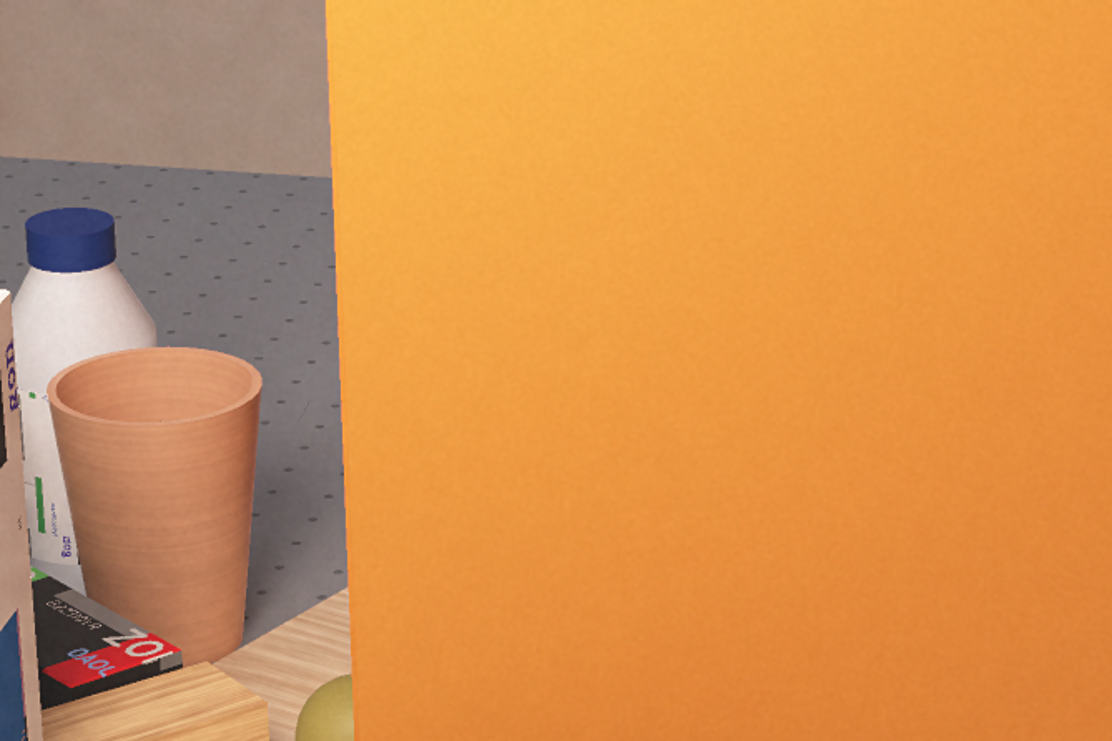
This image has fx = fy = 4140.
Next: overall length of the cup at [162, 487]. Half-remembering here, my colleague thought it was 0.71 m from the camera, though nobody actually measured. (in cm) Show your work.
Distance from the camera ≈ 139.1 cm
Edge pixels: (136, 623), (157, 348)
Size in pixels = sqrt((157 - 136)^2 + (623 - 348)^2) = 276 px
Real size = distance from the camera * size in pixels / focal length = 139.1 * 276 / 4140 = 9.3 cm
